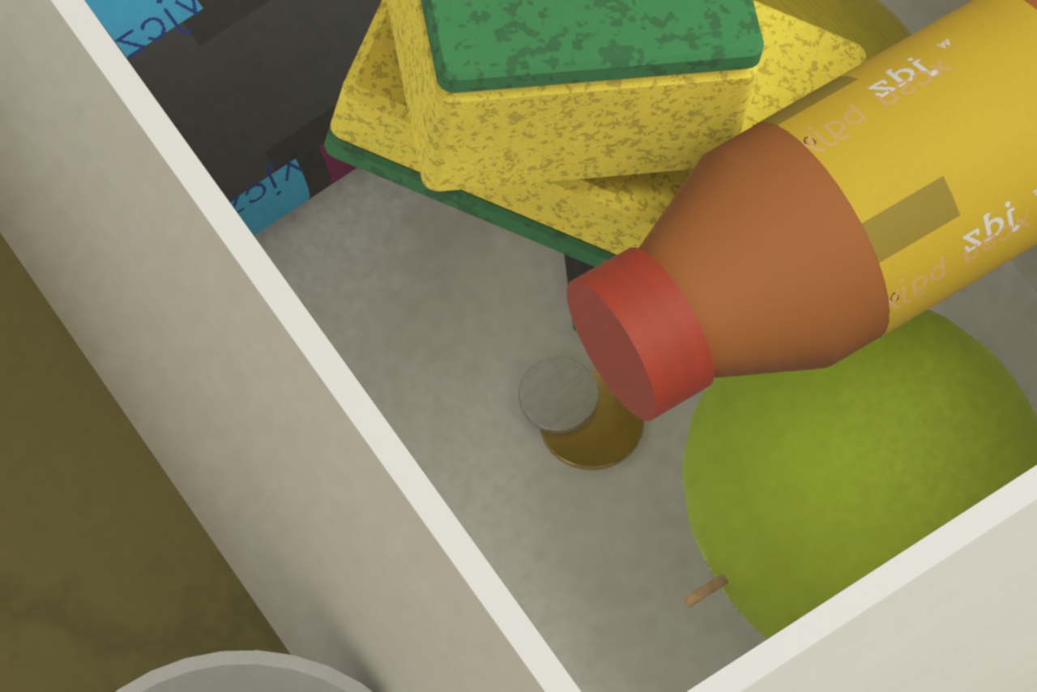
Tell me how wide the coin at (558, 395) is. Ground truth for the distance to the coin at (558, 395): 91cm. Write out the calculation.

Distance = 91.0 cm (given)
Endpoints: (518, 395), (598, 395)
Size in pixels = 598 - 518 = 80 px
Focal length ~ 3880 px
True size = distance * size in pixels / focal length = 91.0 * 80 / 3880 = 1.9 cm
